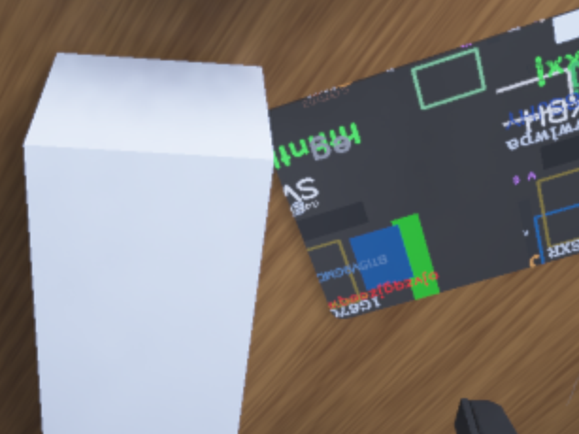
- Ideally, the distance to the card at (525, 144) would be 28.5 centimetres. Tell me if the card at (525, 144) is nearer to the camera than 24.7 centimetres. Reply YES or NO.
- YES
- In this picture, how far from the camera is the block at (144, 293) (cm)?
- approximately 12.9 centimetres
